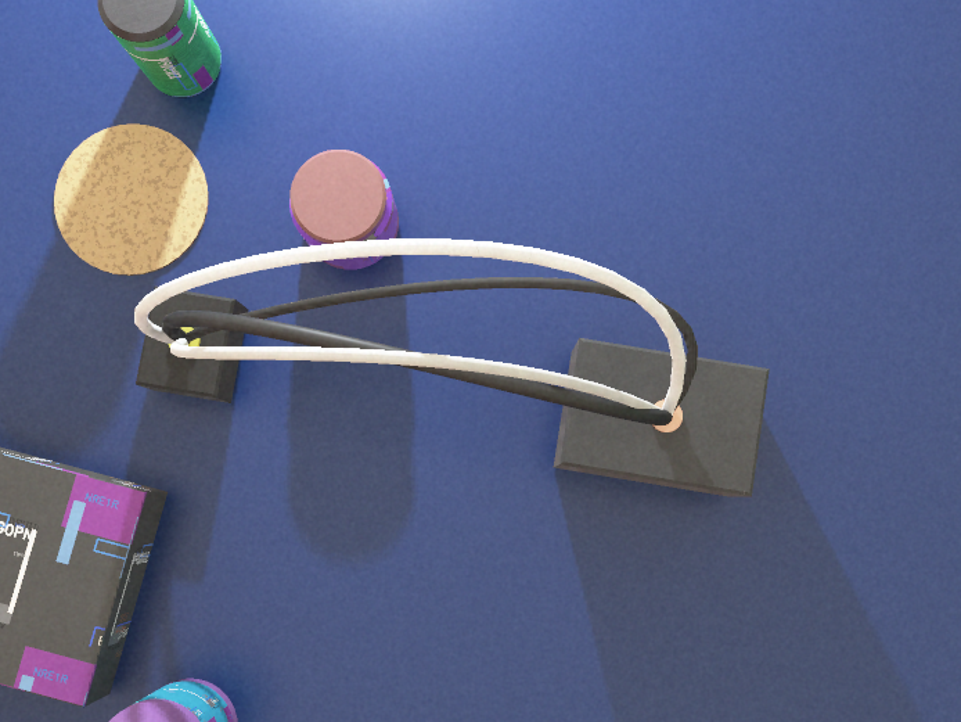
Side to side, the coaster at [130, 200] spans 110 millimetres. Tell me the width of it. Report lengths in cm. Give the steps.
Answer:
True size ≈ 11.0 cm, as given
Answer: 11.0 cm
